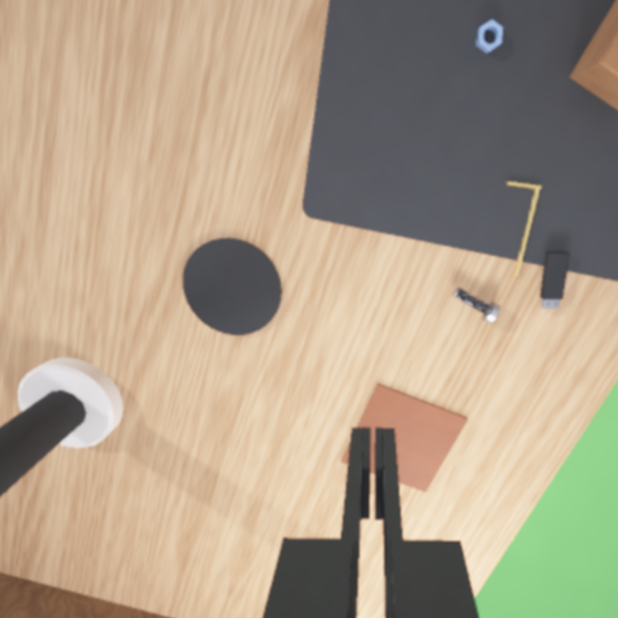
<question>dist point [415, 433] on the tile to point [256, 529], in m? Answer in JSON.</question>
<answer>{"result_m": 0.218}</answer>
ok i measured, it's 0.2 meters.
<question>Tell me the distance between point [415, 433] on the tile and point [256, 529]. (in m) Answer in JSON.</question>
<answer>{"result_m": 0.2}</answer>
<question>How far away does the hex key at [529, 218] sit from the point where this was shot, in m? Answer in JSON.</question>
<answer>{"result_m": 0.342}</answer>
